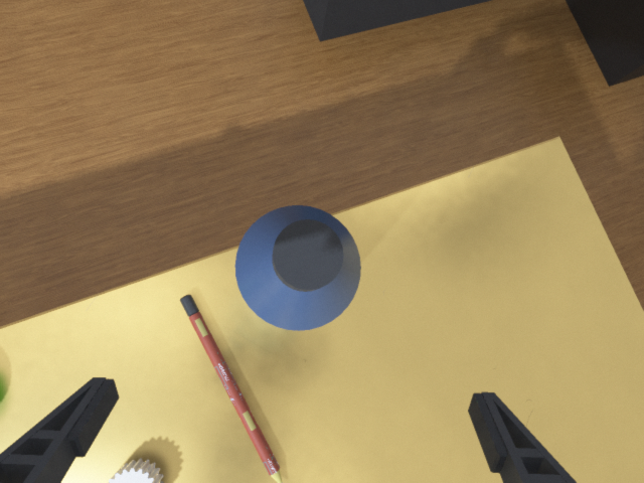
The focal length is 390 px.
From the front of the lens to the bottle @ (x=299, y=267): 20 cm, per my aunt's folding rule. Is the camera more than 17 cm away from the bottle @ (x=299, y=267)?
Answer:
Yes
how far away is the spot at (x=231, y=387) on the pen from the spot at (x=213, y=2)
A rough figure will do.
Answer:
~168 cm
